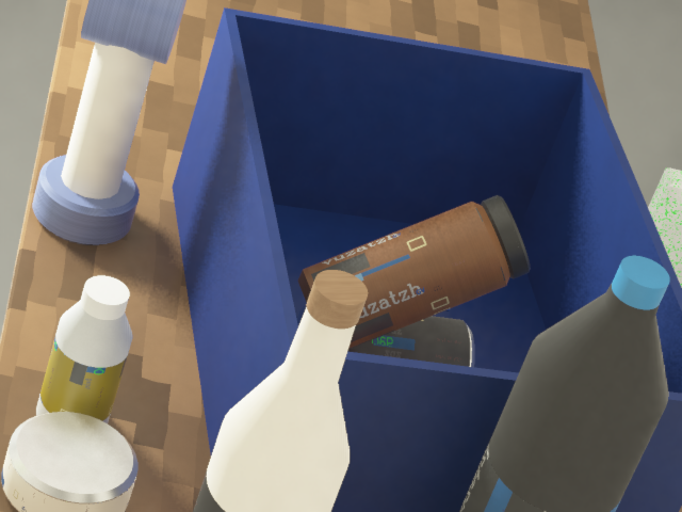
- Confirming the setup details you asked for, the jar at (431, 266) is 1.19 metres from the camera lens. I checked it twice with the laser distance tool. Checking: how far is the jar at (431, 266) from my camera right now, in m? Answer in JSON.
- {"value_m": 1.19}
